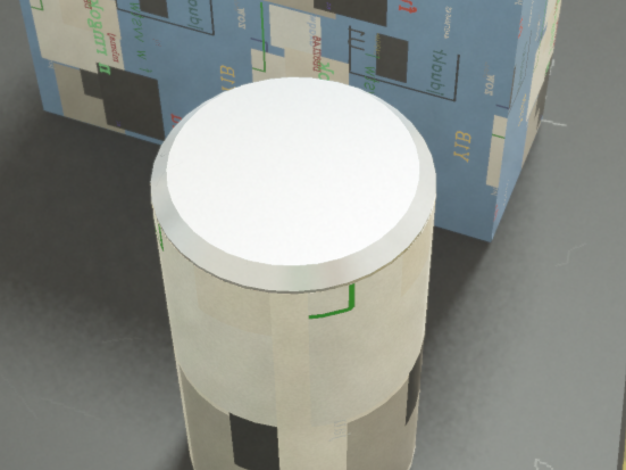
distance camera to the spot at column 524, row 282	0.46 m
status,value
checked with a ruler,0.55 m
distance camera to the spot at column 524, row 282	0.55 m
